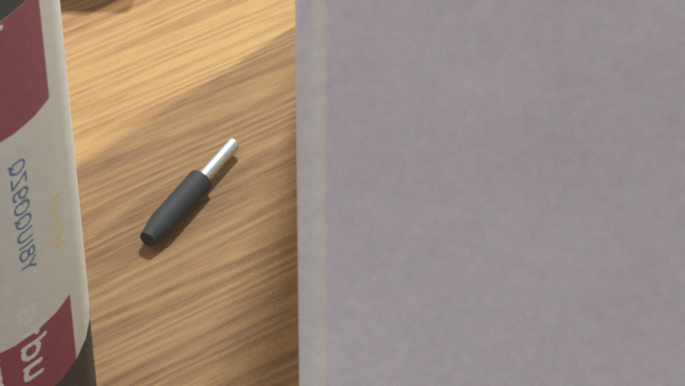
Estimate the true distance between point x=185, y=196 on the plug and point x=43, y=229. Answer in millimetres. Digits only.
130
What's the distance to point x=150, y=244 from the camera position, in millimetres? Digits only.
637
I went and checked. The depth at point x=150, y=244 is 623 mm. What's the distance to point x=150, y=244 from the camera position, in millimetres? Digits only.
623
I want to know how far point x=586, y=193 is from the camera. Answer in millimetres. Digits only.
346
